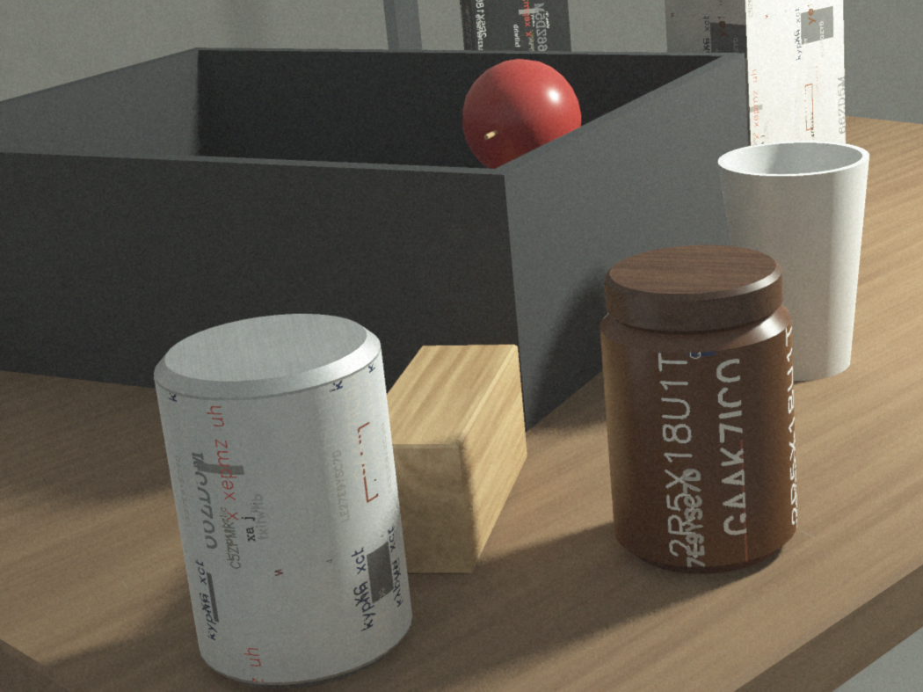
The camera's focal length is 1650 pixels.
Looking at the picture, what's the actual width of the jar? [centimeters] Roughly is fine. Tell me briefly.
Something like 7 cm.
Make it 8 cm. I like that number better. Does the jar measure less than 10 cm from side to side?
Yes
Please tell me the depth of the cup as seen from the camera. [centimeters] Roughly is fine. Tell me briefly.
Around 76 cm.
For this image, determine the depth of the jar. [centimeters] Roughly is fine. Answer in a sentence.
I'd say 58 cm.
